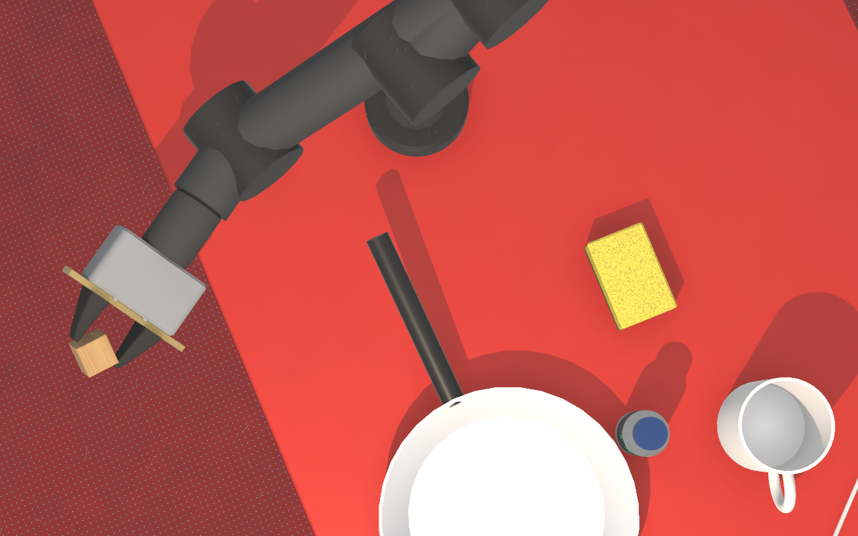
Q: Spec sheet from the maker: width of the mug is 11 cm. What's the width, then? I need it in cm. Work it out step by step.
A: Physical size = 11.0 cm (as stated)
No estimate is needed, so the answer is 11.0 cm.
